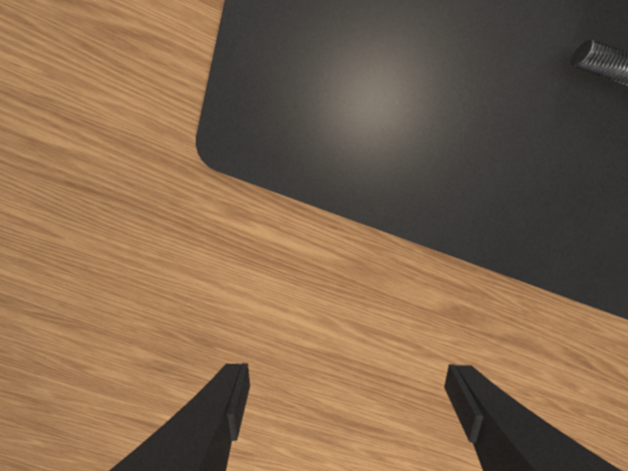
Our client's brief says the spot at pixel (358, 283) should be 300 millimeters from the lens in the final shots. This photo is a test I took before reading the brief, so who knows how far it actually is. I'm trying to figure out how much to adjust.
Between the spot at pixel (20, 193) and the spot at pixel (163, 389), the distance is 175 millimeters.
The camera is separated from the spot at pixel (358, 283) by 217 millimeters.
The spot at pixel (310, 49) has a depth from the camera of 163 millimeters.
